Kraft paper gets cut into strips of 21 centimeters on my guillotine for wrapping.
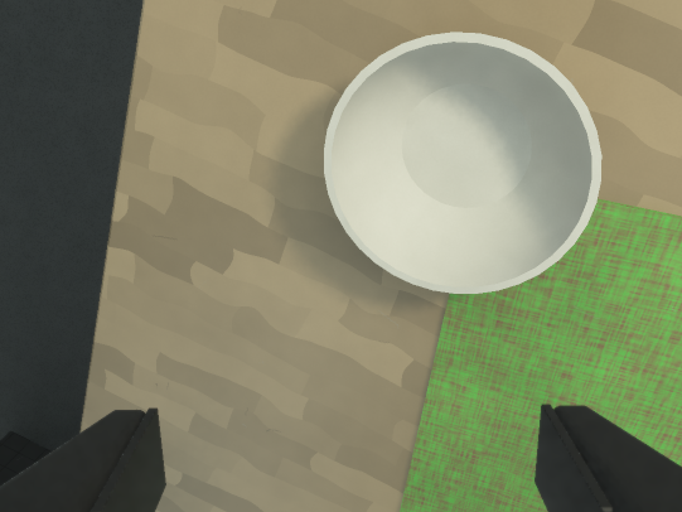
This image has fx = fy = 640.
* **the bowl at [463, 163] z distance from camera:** 25 centimeters
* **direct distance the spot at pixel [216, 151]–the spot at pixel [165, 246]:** 6 centimeters
